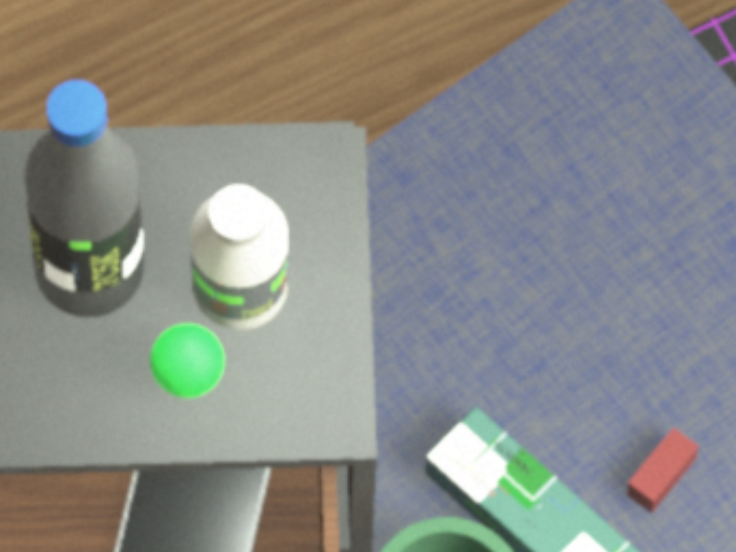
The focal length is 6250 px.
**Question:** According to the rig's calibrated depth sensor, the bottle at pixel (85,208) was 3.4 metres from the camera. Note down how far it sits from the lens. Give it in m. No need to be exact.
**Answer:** Relative to the camera, the bottle at pixel (85,208) sits at a depth of 3.4 metres.

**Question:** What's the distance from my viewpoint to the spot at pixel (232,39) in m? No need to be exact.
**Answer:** The distance from the camera to the spot at pixel (232,39) is 4.9 metres.

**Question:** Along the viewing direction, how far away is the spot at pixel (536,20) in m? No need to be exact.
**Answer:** The z-distance from the camera to the spot at pixel (536,20) is 4.9 metres.

